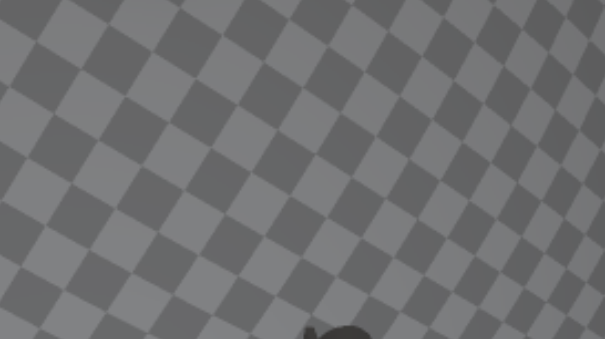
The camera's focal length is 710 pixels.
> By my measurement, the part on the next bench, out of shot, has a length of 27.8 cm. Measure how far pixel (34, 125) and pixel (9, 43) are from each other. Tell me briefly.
About 5.1 cm apart.
